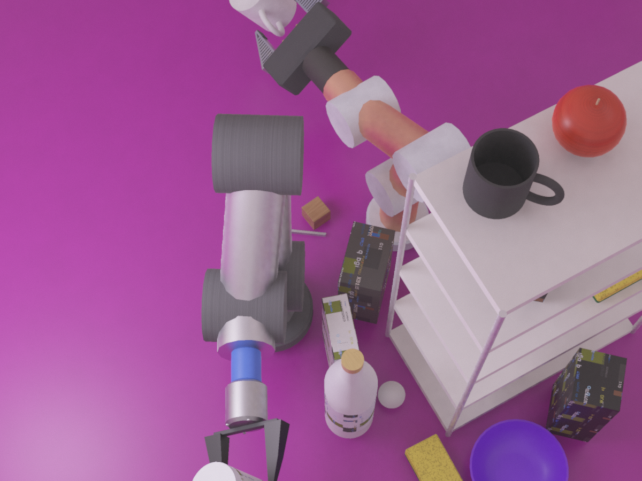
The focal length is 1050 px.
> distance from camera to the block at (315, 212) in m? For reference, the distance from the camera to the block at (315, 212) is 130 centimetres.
1.3 meters from the camera.
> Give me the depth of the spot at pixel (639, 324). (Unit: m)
The camera is 1.23 meters from the spot at pixel (639, 324).
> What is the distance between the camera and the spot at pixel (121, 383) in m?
The depth is 1.24 meters.
